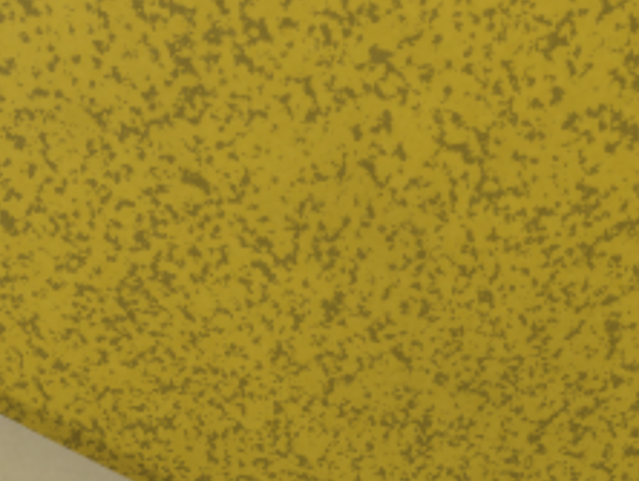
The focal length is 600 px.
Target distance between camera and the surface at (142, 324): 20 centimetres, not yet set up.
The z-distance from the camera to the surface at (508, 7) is 10 centimetres.
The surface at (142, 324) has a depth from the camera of 12 centimetres.
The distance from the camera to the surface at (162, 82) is 10 centimetres.
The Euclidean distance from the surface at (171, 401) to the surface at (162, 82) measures 6 centimetres.
